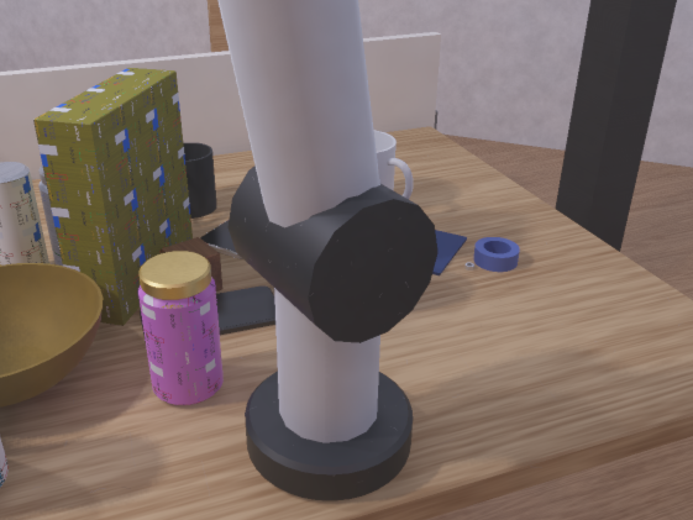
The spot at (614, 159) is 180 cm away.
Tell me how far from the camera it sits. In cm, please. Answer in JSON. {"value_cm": 180}
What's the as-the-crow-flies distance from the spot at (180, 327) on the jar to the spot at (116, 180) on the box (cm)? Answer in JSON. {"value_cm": 18.1}
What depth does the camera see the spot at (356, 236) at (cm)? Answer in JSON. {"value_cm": 43.6}
